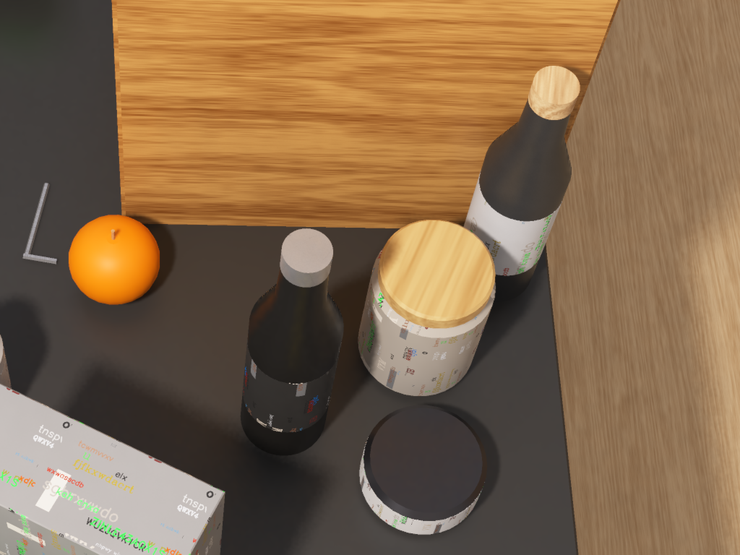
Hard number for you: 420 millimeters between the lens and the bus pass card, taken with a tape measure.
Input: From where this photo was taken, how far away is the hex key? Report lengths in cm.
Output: 118.8 centimetres
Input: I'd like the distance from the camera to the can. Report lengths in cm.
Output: 109.2 centimetres
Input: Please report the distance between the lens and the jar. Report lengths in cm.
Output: 106.1 centimetres
